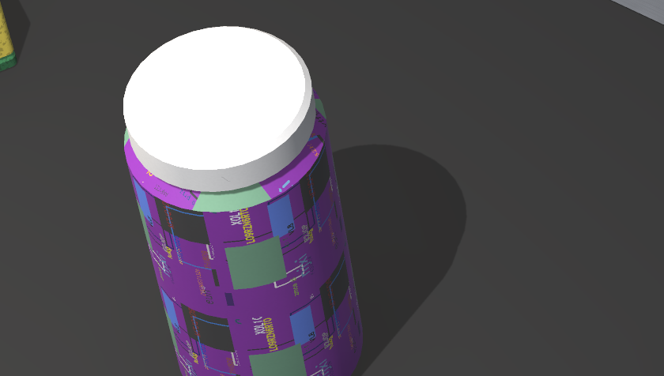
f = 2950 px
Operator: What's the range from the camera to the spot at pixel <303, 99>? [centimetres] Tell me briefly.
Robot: About 94.7 cm.
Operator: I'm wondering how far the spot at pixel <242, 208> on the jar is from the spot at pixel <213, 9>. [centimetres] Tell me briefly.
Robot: Somewhere around 24 cm.
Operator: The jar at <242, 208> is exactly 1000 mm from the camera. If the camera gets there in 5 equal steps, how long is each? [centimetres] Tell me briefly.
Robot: It works out to 20 cm.
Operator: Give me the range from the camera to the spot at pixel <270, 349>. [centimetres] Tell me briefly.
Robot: It's 106.2 cm away.
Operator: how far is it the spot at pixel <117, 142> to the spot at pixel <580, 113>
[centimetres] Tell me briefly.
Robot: It comes to 18.8 cm.
